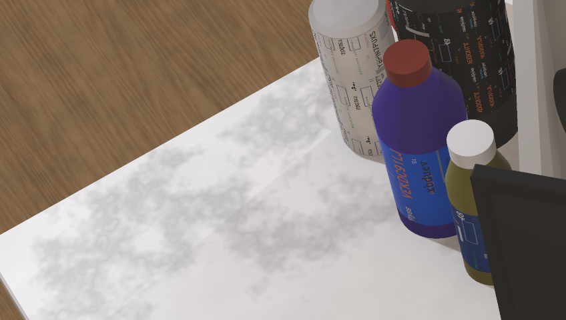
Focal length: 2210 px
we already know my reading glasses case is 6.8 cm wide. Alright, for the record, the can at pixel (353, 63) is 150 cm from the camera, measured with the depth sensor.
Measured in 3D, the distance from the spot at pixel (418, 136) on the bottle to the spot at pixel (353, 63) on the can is 8.8 cm.
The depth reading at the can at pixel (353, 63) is 150 cm.
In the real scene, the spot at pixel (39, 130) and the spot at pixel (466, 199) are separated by 138.3 cm, point to point.
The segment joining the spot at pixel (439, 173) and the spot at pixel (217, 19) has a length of 135.2 cm.
